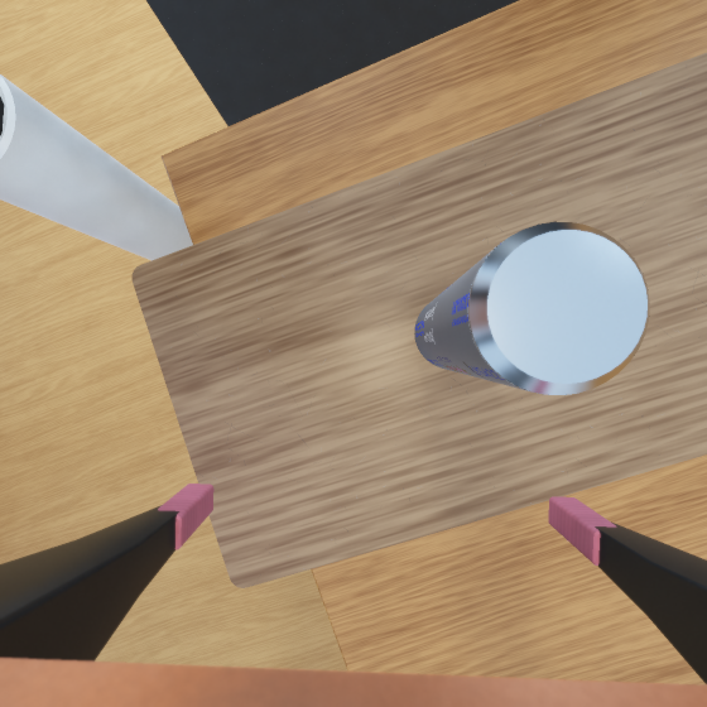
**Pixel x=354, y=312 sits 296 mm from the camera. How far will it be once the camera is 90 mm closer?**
206 mm

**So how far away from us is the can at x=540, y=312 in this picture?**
116 mm

